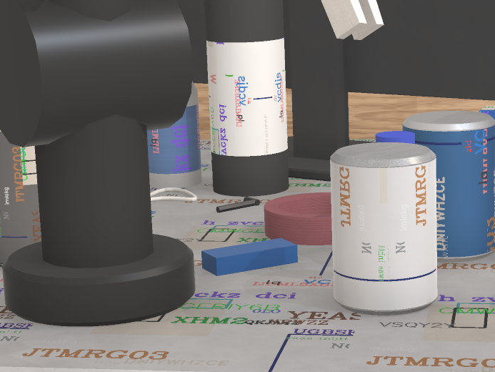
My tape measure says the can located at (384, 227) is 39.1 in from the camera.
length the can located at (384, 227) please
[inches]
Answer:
5.1
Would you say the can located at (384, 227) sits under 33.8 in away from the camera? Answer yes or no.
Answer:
no
